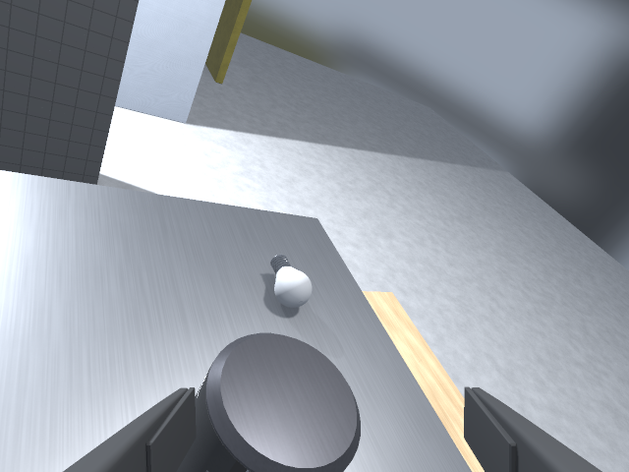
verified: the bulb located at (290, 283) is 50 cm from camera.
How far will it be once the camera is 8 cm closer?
42 cm
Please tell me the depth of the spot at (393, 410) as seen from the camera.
47.1 cm
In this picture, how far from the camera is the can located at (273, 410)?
21.2 cm
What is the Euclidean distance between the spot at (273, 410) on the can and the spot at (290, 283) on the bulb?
28.9 cm
